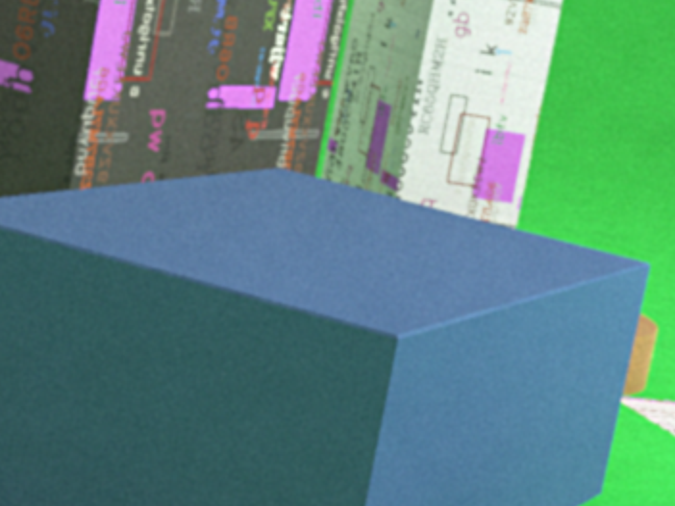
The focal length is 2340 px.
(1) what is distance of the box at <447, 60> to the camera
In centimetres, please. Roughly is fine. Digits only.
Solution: 98
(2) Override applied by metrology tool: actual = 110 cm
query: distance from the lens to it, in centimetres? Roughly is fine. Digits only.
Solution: 110
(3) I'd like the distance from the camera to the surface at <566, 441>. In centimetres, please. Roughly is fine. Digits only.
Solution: 79
